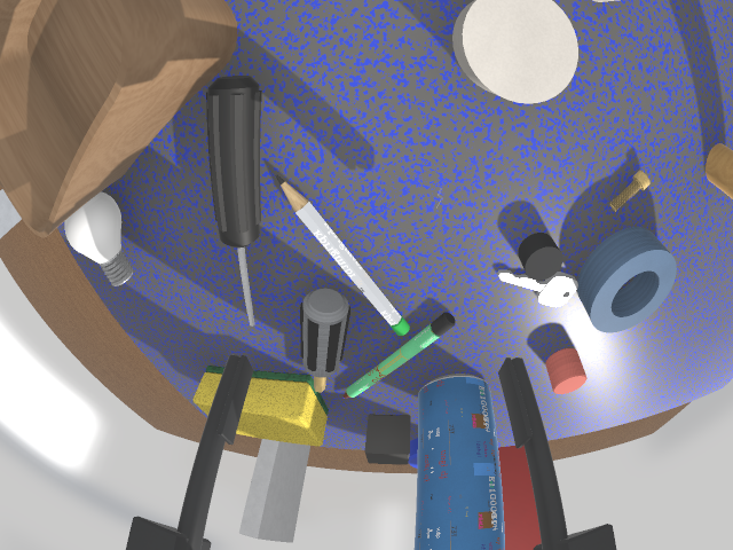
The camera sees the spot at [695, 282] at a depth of 122 mm.
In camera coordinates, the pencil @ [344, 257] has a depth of 130 mm.
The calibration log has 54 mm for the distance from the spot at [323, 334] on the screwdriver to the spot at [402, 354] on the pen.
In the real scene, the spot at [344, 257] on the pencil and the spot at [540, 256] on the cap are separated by 84 mm, point to point.
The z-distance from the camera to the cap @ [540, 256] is 115 mm.
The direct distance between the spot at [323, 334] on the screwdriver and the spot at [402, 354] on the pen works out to 54 mm.
